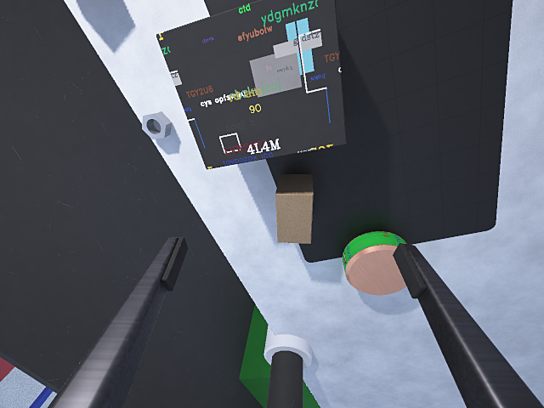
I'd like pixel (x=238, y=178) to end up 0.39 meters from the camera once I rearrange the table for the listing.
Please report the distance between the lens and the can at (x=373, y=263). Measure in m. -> 0.286 meters
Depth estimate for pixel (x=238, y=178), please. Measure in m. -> 0.29 meters
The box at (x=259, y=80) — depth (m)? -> 0.17 meters
